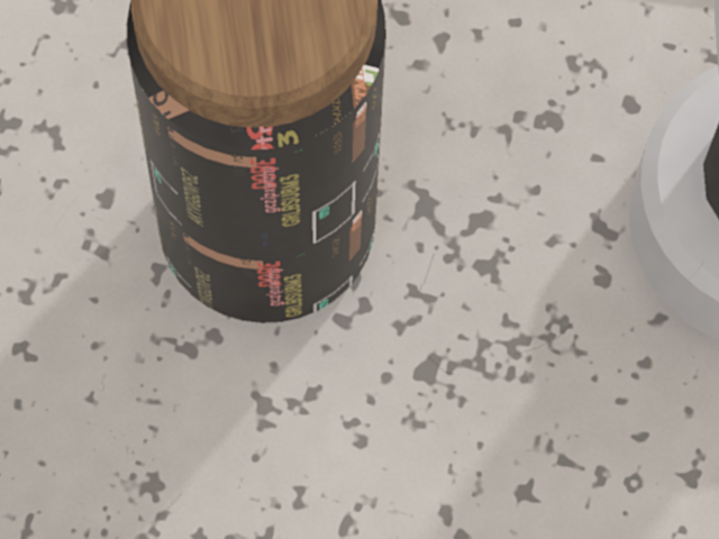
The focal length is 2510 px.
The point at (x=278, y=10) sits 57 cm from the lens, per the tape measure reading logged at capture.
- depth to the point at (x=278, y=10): 57 cm
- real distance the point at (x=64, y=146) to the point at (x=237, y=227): 11 cm
